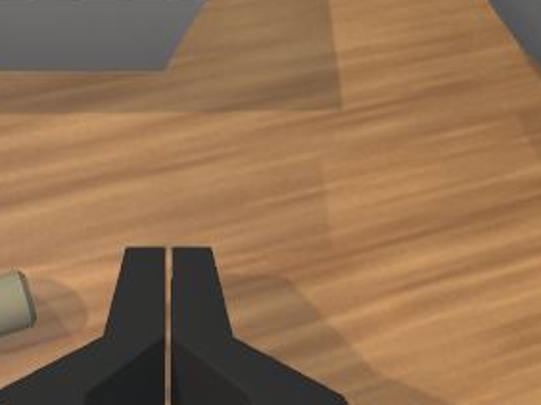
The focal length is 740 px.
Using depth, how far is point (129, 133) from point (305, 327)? around 48mm
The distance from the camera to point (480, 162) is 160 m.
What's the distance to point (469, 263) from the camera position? around 152mm
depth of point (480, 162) 160 m can't be right. It looks like about 157mm.
